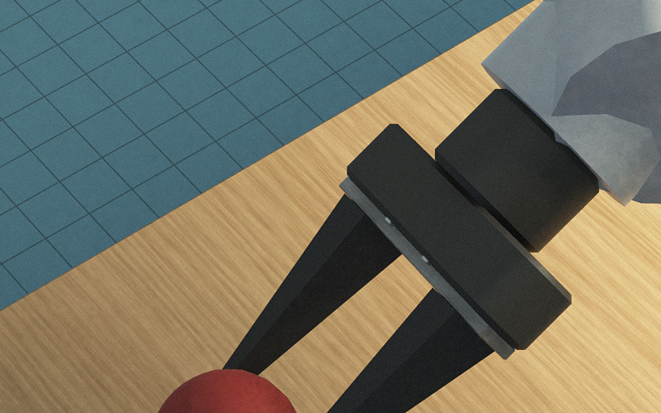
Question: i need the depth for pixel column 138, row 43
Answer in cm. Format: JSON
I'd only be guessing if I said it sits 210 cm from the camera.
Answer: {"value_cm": 215}

